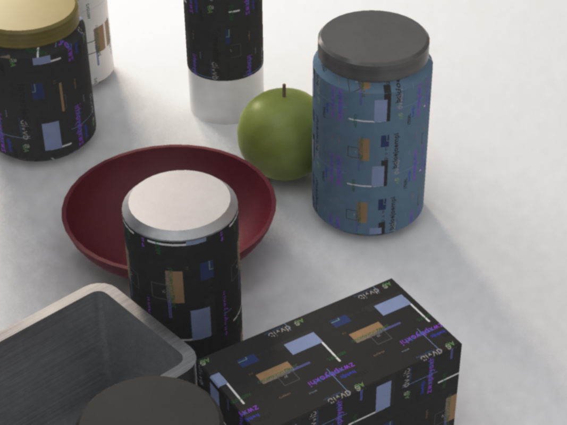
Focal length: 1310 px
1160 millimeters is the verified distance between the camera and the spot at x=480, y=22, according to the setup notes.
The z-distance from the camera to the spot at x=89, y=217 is 908 millimeters.
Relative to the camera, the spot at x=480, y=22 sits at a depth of 1160 millimeters.
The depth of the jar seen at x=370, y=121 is 851 millimeters.
